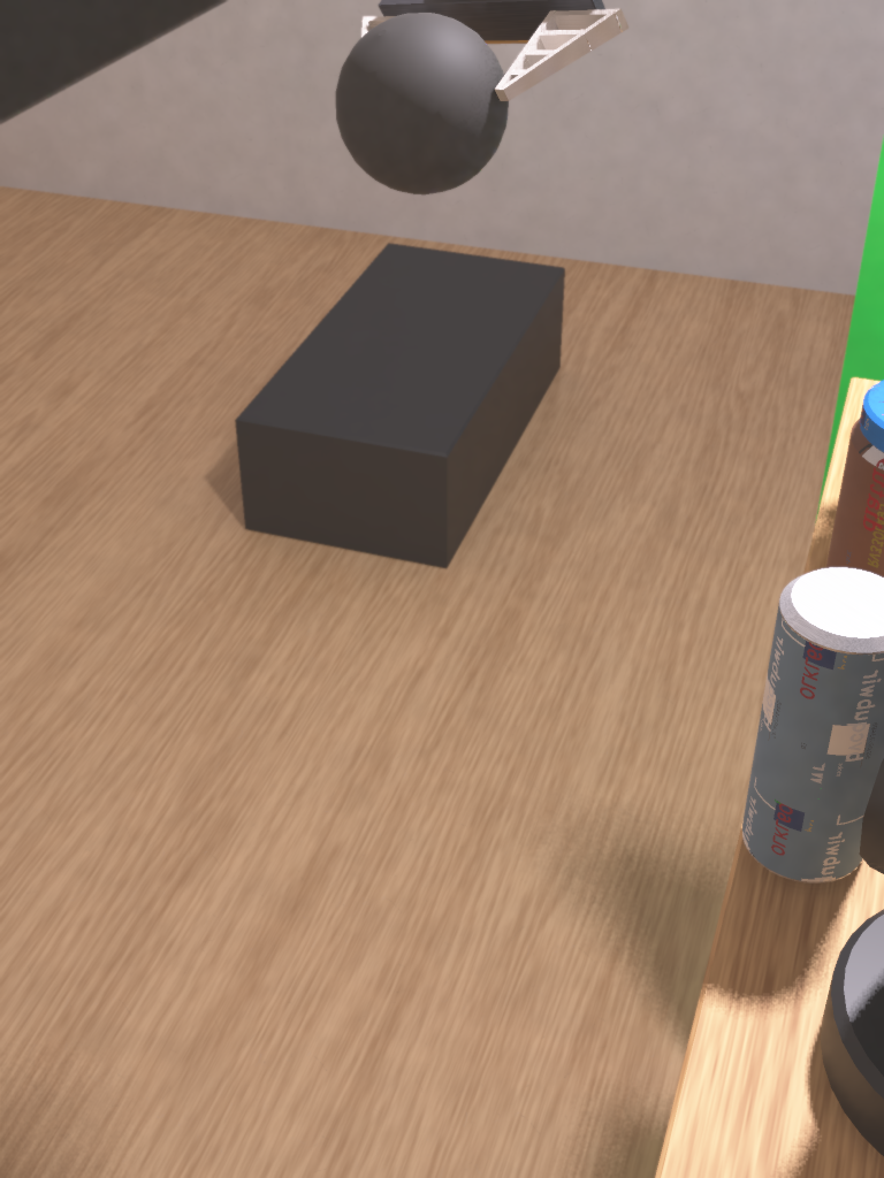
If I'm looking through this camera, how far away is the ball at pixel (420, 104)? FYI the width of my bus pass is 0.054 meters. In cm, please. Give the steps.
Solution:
True size: about 7.2 cm
Opposite edges: (336, 103), (508, 103)
Size in pixels = 508 - 336 = 172 px
Focal length: about 1530 px
Distance from the camera = focal length * true size / size in pixels = 1530 * 7.2 / 172 = 64.0 cm
